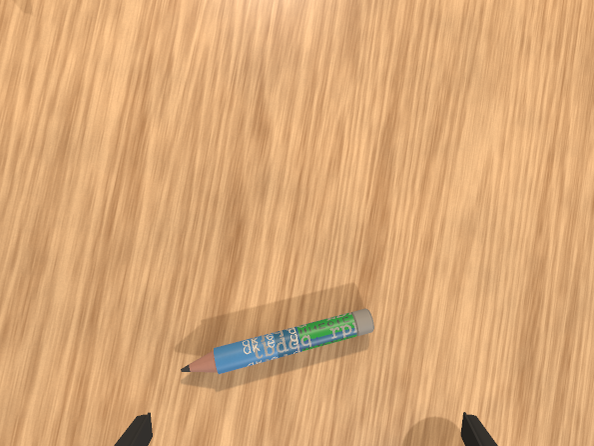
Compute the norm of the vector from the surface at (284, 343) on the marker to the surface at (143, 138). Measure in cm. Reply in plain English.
Straight line: 12.9 cm.
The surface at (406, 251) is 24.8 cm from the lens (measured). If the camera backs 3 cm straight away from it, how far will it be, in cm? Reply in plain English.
That would be 27.8 cm.
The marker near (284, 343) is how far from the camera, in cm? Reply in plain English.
It's 22.4 cm away.
